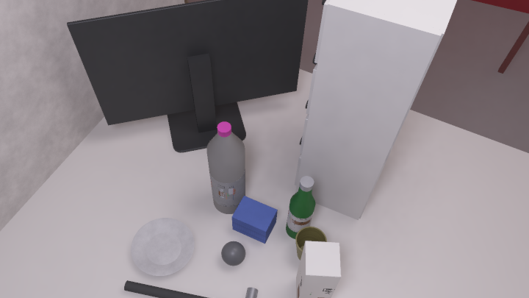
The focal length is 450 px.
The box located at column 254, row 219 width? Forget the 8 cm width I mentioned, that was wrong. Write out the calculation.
Depth ≈ 113.1 cm
Edges: (235, 210), (273, 227)
Apparent span = √((273 - 235)² + (227 - 210)²) = 42 px
Real span = depth × apparent span / focal length = 113.1 × 42 / 450 = 10.6 cm
